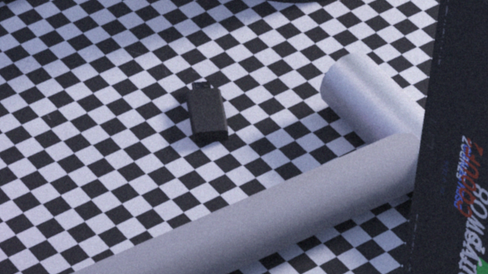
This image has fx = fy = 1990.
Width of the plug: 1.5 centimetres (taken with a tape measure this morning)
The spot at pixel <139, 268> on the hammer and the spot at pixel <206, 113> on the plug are 11.1 centimetres apart.
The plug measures 1.5 centimetres across.
